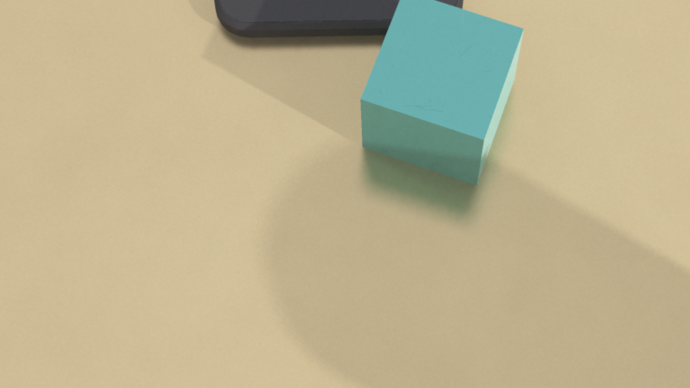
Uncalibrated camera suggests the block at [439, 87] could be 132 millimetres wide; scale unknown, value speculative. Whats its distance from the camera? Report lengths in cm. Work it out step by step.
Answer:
Actual span ~ 3.9 cm
Edge pixels: (375, 64), (503, 108)
Span in the image = sqrt((503 - 375)**2 + (108 - 64)**2) = 135 px
Focal length ~ 1500 px
Distance = focal length * actual span / span in the image = 1500 * 3.9 / 135 = 43.3 cm
